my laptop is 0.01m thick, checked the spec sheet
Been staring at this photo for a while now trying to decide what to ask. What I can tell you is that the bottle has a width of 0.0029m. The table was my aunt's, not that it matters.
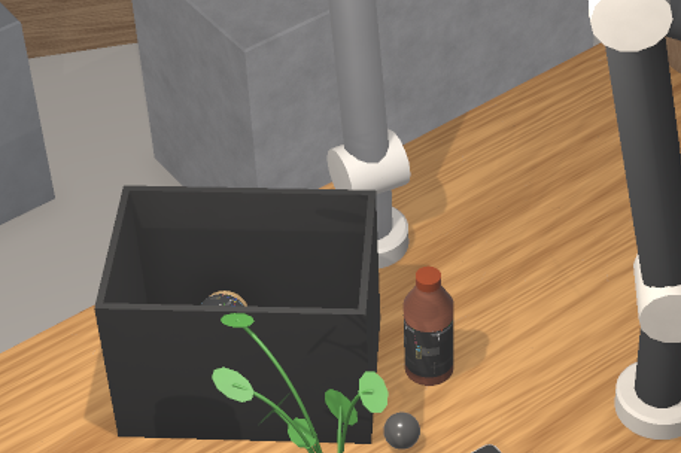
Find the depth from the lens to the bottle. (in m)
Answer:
around 2.1m
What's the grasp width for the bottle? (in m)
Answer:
0.0029m can't be right. It looks like about 0.06m.
